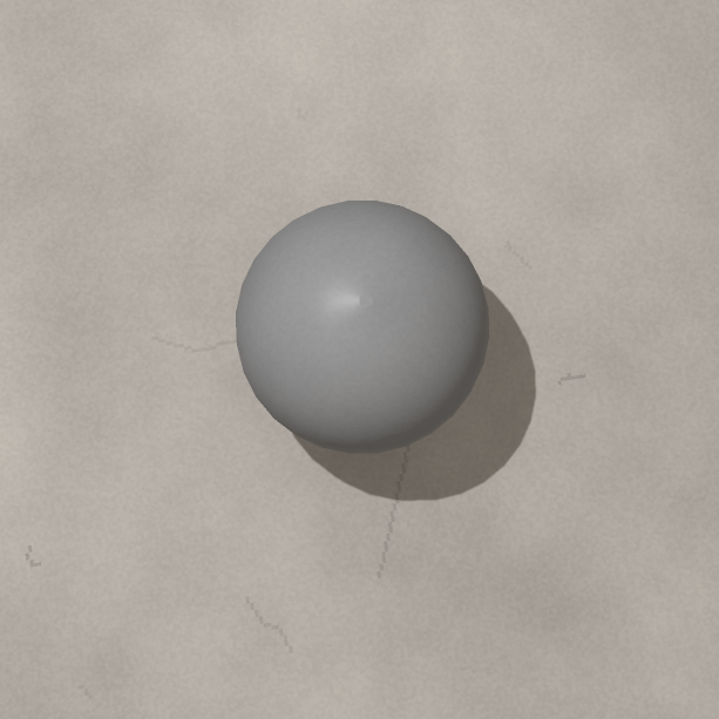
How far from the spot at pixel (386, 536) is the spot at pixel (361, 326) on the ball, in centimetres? 5.2 cm.
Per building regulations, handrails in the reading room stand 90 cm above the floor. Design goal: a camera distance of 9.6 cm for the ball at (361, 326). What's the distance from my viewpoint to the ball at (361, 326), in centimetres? 32.9 cm.
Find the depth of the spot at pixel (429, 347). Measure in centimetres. 33.2 cm.
